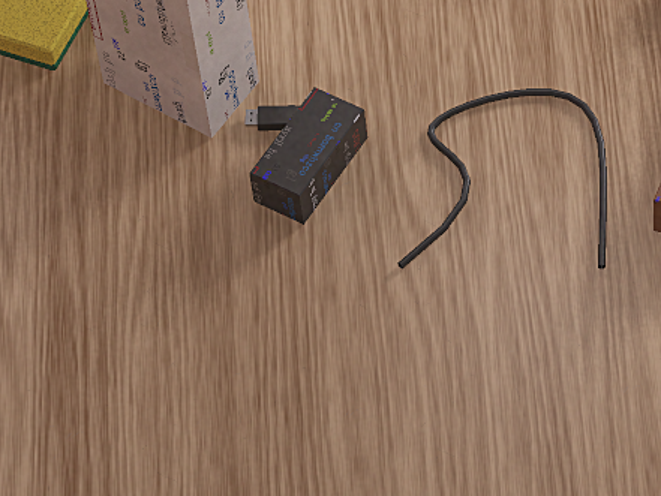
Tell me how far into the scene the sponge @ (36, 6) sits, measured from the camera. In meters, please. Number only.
2.64

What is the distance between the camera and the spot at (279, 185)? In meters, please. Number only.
2.51

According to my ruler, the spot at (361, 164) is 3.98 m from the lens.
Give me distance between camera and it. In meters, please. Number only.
3.98

